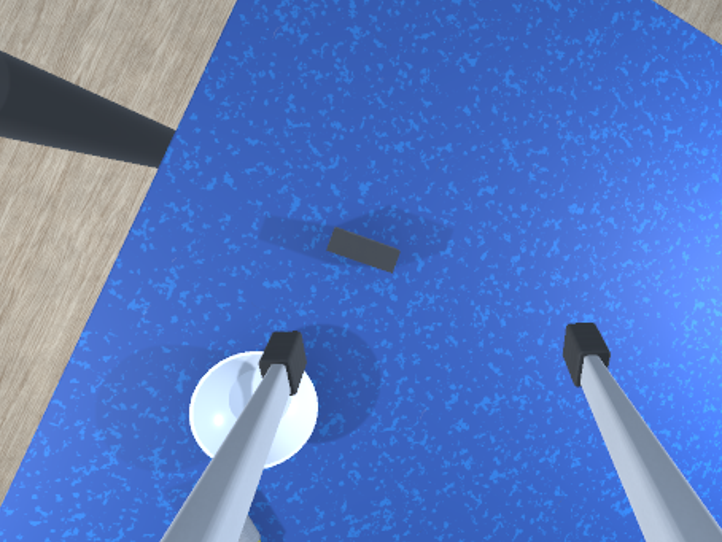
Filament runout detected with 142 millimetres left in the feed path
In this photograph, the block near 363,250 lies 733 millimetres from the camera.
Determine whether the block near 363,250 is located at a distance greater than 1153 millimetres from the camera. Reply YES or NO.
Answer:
NO
